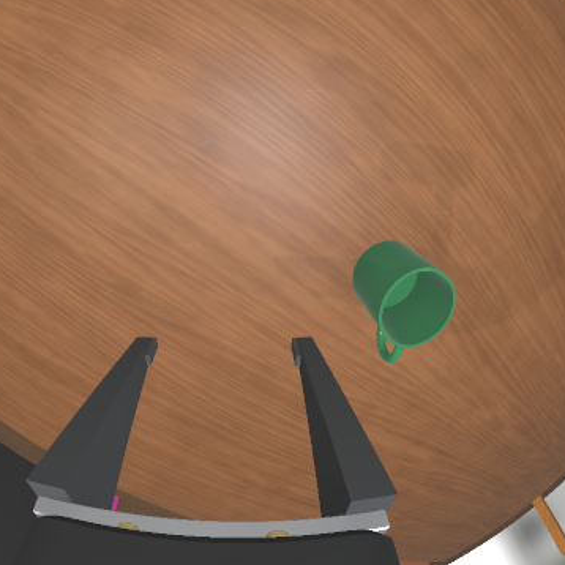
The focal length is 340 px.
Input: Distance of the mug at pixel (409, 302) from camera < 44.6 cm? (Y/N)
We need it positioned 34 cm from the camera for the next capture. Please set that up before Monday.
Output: Y
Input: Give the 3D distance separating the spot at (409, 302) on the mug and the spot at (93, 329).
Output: 35.6 cm
